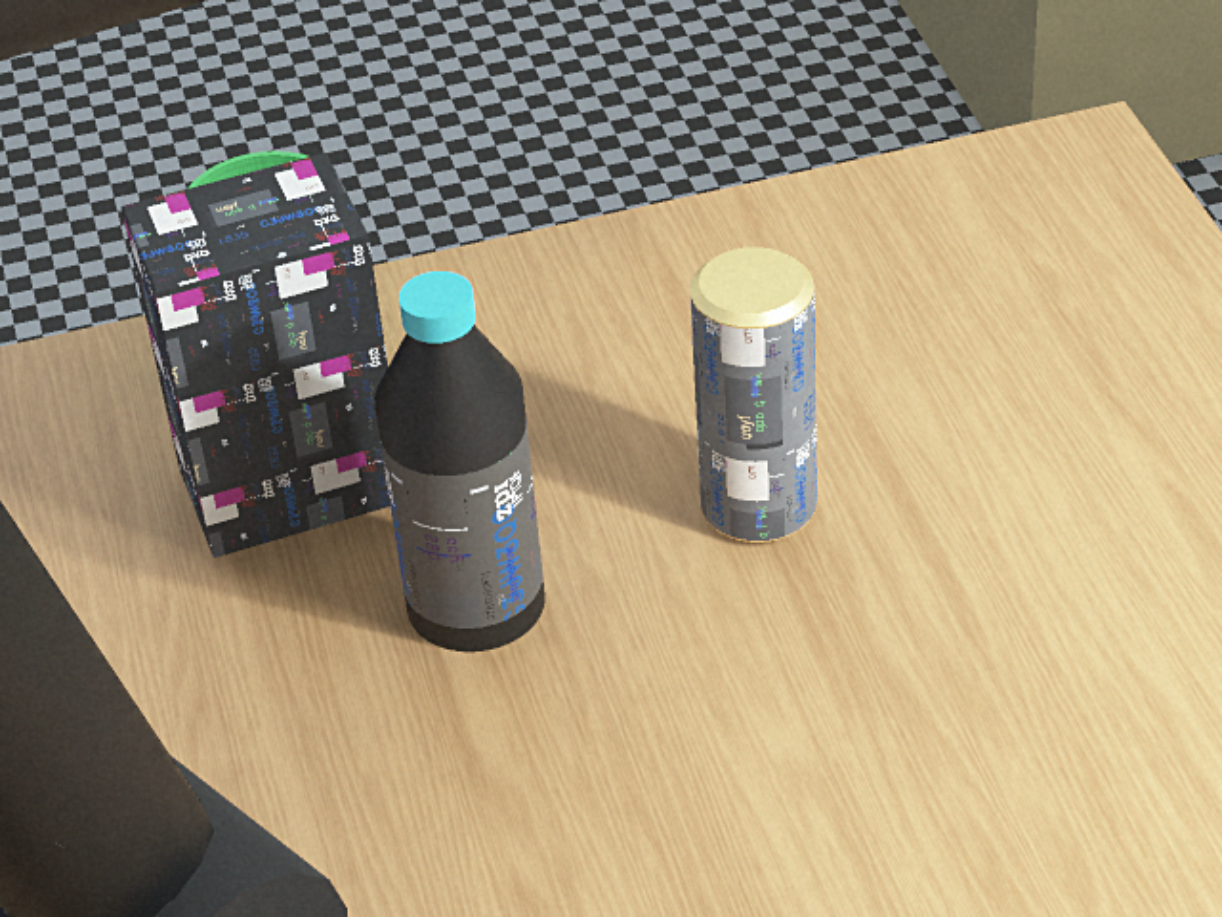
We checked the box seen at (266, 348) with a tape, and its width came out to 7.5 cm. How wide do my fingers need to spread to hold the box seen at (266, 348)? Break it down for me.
Real span ≈ 7.5 cm, as given
No estimate is needed, so the answer is 7.5 cm.
